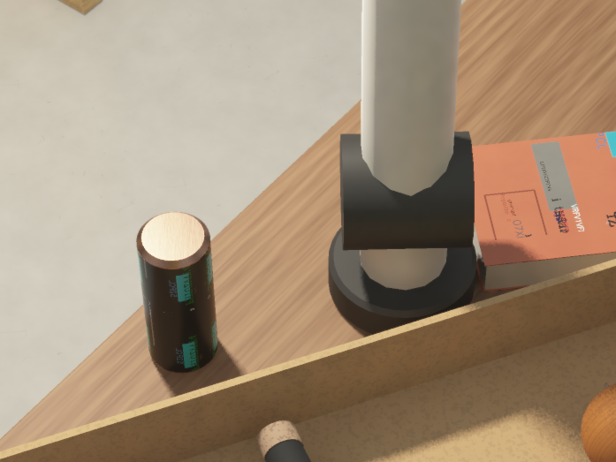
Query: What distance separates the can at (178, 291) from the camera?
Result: It's 1.4 m away.
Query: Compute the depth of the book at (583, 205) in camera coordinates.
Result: The camera is 1.54 m from the book at (583, 205).
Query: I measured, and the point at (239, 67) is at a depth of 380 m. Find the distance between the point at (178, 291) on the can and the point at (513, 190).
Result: It's about 0.31 m.
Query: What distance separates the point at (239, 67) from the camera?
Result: Roughly 2.6 m. The 380 m figure must have the wrong number or unit.
